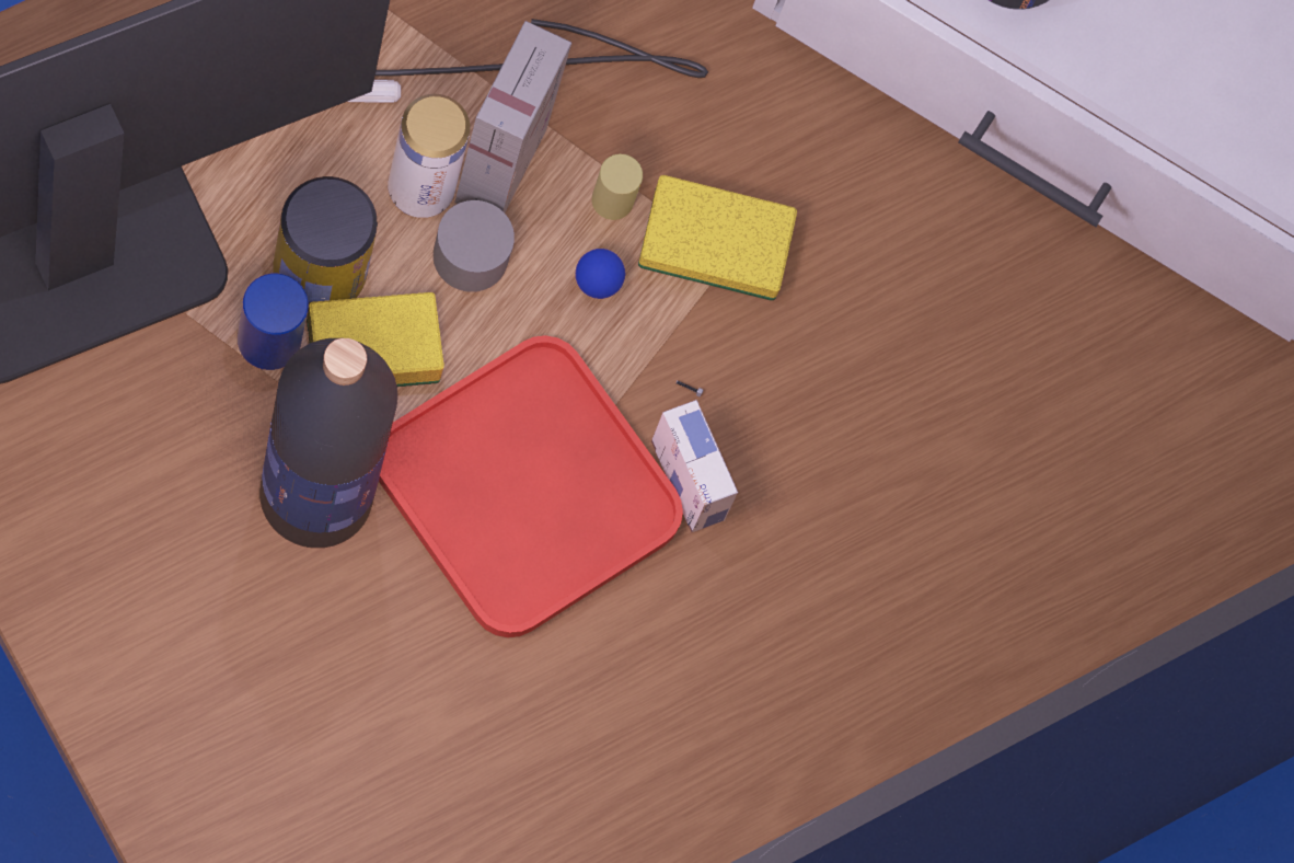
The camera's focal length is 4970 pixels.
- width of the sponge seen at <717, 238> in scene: 0.08 metres
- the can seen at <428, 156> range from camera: 3.79 metres
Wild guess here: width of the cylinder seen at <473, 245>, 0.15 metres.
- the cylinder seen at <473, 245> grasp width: 0.06 metres
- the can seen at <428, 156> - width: 0.05 metres
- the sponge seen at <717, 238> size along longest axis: 0.11 metres
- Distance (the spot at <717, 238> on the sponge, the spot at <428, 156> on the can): 0.26 metres
